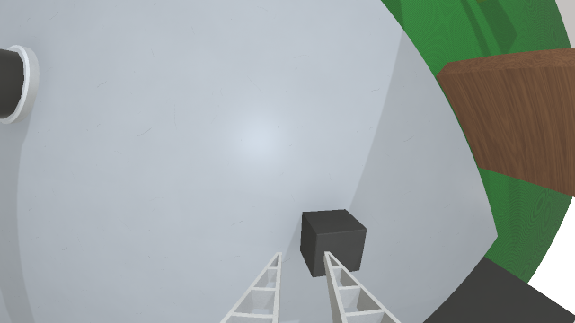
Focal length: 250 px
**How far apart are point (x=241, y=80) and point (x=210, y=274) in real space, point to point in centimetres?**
About 19.9 centimetres.

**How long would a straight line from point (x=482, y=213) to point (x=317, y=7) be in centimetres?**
About 38.4 centimetres.

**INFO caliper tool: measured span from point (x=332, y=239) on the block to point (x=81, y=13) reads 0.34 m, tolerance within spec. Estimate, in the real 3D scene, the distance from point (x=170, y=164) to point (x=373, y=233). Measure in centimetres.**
About 23.1 centimetres.

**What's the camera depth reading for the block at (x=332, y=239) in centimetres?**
About 19.8 centimetres.

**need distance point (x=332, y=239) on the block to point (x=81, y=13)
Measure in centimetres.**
34 centimetres.

